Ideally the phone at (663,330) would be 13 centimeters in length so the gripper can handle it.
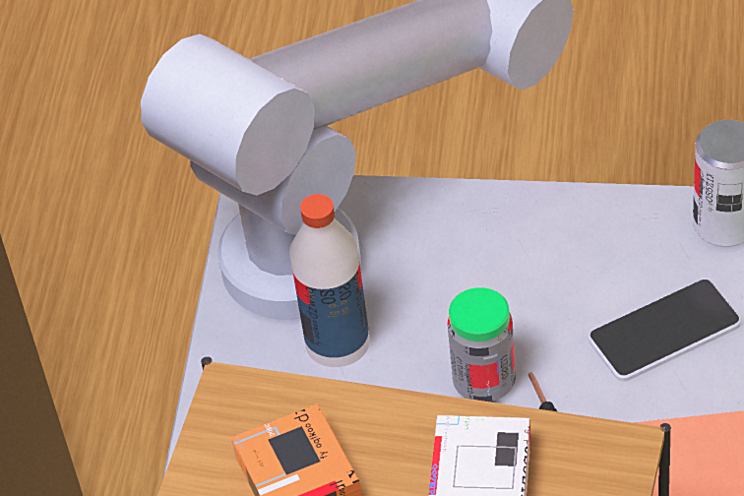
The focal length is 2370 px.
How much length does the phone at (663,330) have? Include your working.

Depth ≈ 230.7 cm
Opposite edges: (602, 358), (726, 299)
Size in pixels = √((726 − 602)² + (358 − 299)²) = 137 px
Actual size = depth × size in pixels ÷ focal length = 230.7 × 137 ÷ 2370 = 13.3 cm
